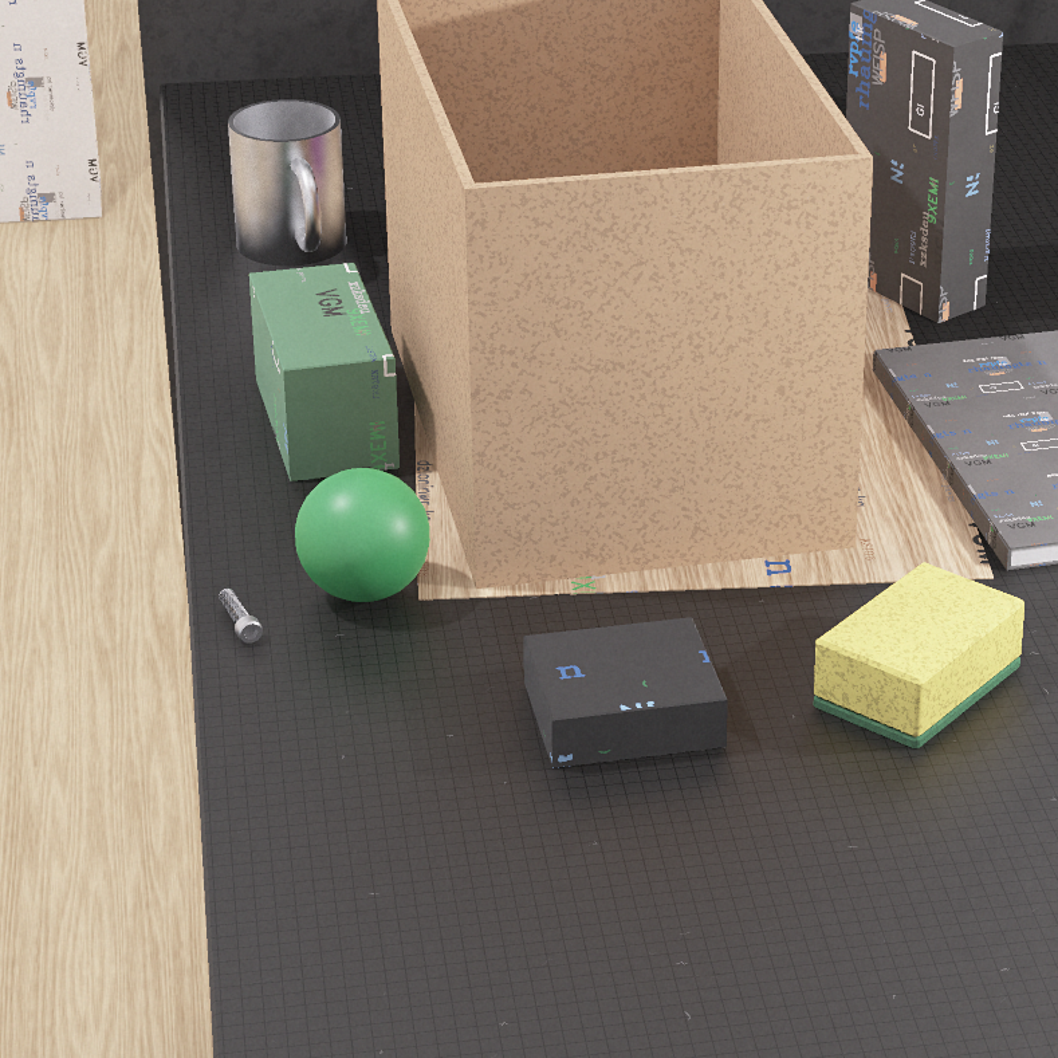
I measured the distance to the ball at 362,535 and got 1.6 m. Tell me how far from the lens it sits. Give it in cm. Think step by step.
Depth ≈ 160.0 cm, as given
There's nothing to calculate: the depth is 160.0 cm.
